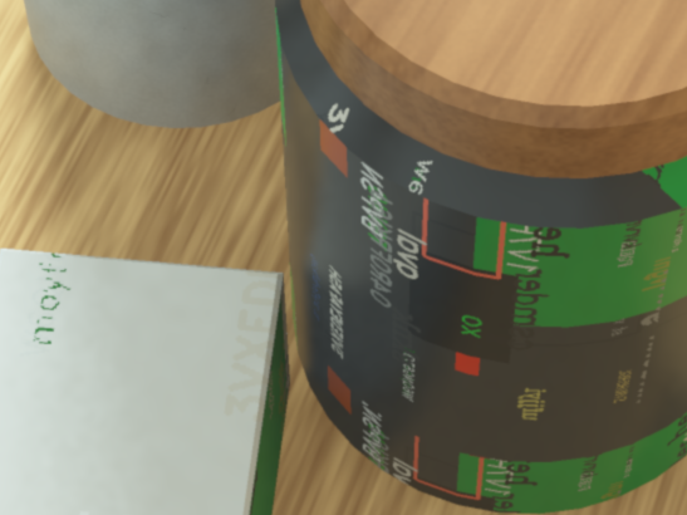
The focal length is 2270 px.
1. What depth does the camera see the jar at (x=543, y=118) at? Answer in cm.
28
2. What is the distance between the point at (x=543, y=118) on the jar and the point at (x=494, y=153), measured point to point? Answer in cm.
1
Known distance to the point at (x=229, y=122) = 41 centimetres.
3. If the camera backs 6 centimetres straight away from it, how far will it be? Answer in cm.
47
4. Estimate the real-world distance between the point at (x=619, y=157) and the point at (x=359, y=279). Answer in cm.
5
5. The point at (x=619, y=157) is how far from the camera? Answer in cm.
28
